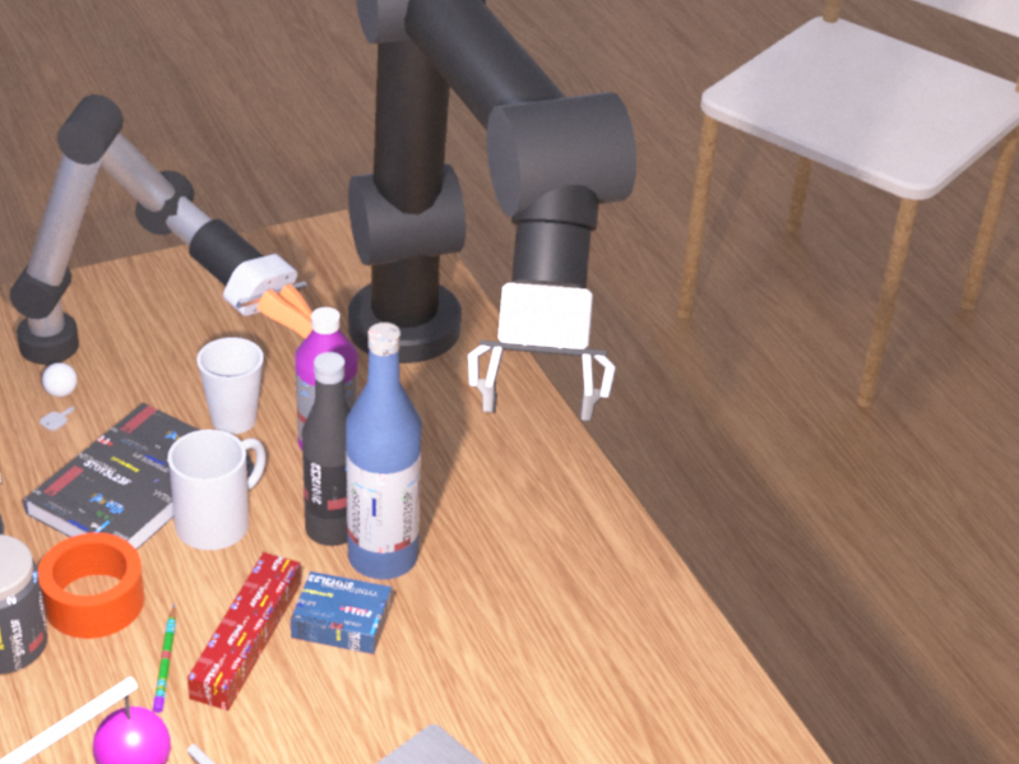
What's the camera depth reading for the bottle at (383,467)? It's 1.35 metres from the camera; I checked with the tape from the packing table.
1.35 metres
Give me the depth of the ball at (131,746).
1.13 metres
